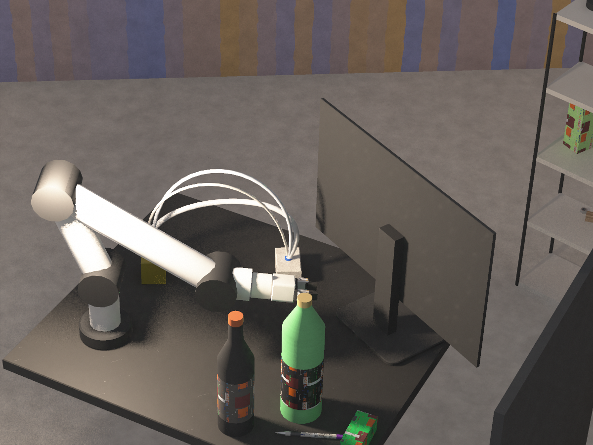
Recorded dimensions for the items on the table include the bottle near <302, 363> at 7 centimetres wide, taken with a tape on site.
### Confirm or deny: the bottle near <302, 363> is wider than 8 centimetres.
Nope.

